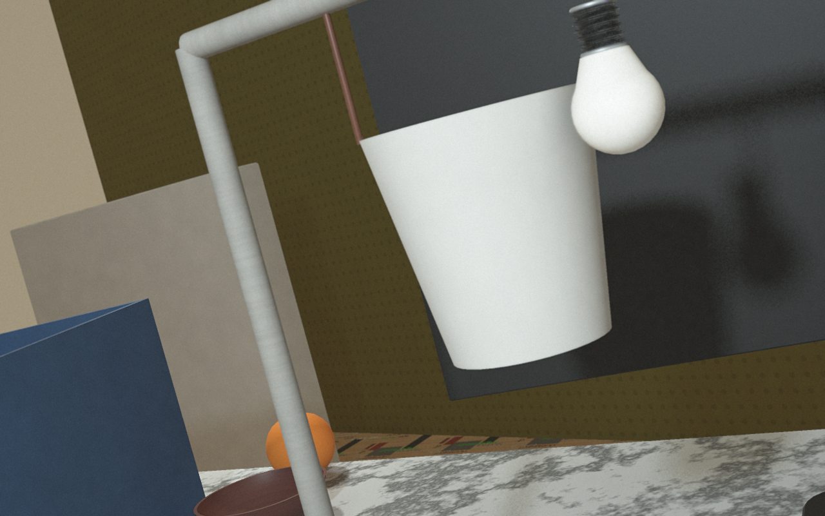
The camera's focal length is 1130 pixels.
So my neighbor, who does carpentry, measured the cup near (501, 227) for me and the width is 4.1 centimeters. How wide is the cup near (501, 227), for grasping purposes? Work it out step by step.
Physical span = 4.1 cm (as stated)
No estimate is needed, so the answer is 4.1 cm.
